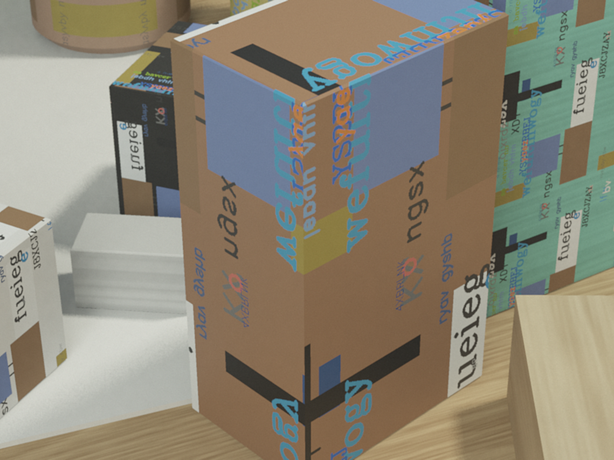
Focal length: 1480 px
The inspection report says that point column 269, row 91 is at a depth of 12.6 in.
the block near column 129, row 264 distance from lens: 16.8 in
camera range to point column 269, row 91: 12.6 in
